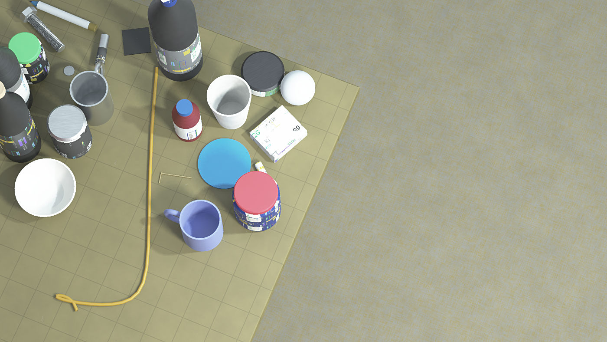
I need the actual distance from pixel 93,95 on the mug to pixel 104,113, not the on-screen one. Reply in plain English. The direct distance between pixel 93,95 on the mug and pixel 104,113 works out to 0.07 m.
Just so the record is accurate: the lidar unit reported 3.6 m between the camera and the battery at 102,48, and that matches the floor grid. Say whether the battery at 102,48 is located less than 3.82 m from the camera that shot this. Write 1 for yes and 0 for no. 1
